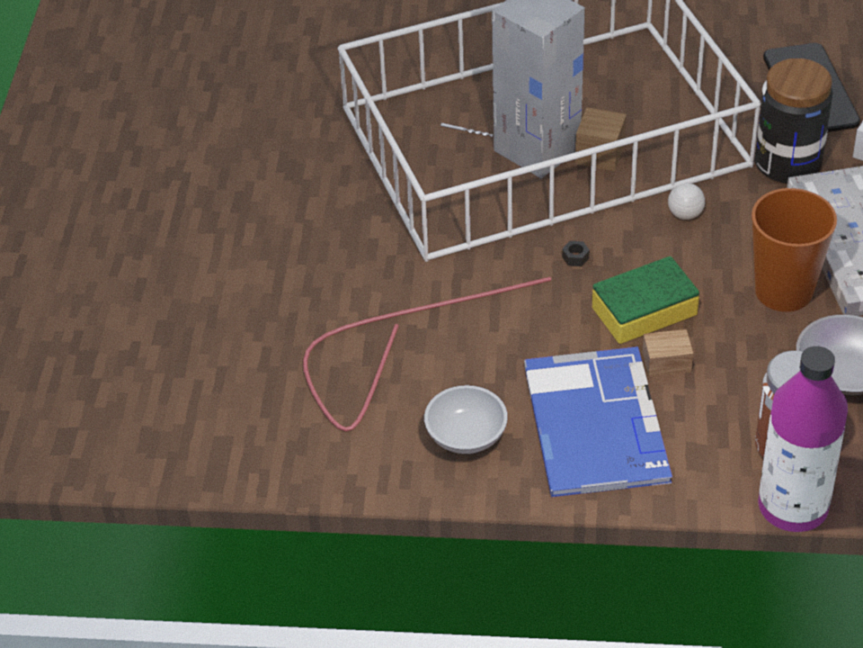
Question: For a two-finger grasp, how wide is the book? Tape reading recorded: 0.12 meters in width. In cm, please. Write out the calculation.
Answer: Actual size = 12.0 cm (as stated)
Answer: 12.0 cm
